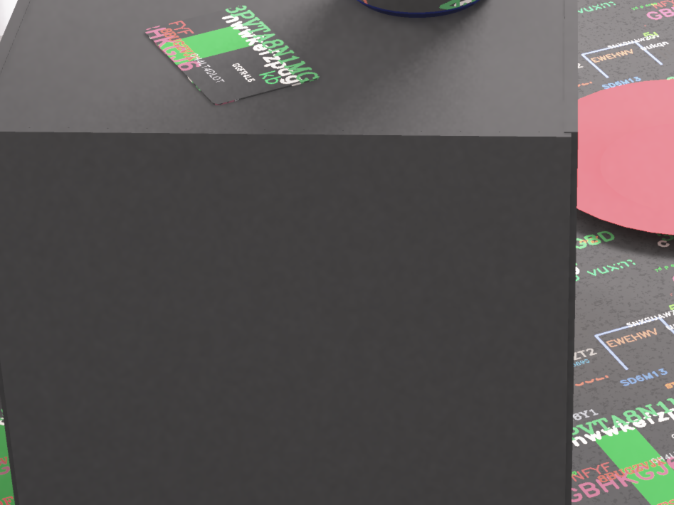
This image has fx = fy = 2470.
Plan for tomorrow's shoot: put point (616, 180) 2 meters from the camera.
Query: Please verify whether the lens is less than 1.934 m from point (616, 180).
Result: Yep
